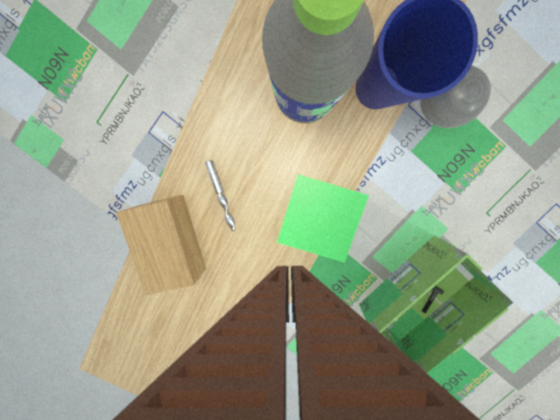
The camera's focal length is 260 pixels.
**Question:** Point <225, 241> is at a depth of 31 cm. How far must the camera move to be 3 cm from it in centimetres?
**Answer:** 28 cm

